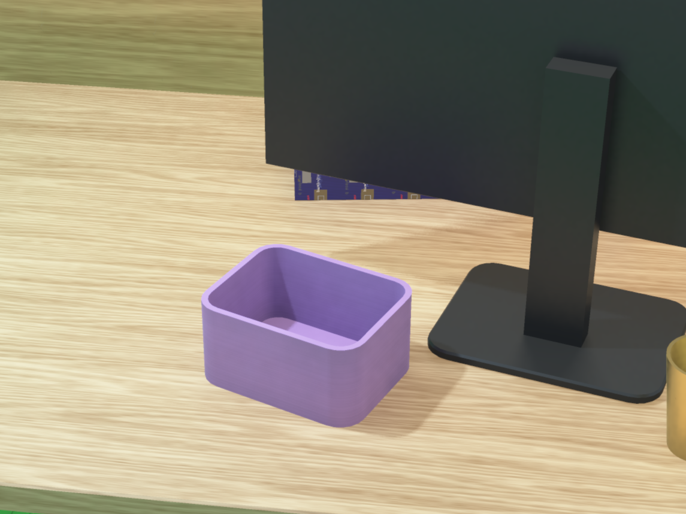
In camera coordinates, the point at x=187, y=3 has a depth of 1.97 meters.
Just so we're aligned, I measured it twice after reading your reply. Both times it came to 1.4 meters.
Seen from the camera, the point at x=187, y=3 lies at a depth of 1.4 meters.
